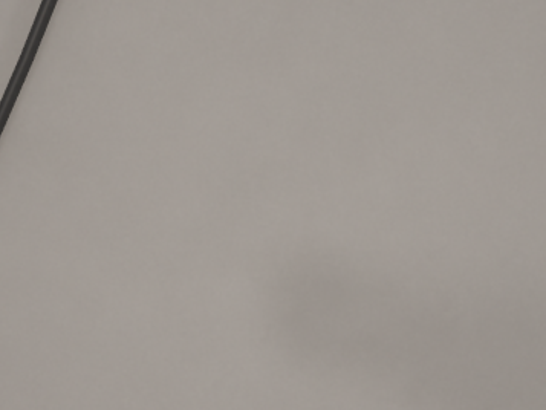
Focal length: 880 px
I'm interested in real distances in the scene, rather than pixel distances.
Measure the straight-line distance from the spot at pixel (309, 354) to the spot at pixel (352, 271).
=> It comes to 2.7 cm.
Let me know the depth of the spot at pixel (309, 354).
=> The spot at pixel (309, 354) sits about 24.3 cm away.
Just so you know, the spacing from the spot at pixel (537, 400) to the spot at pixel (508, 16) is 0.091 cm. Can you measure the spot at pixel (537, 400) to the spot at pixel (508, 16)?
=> That 0.091 cm doesn't fit this picture. I'd estimate 10.4 cm.
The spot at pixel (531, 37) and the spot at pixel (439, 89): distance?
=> Looks like 2.5 cm.
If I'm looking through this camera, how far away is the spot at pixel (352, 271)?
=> Roughly 23.8 cm.
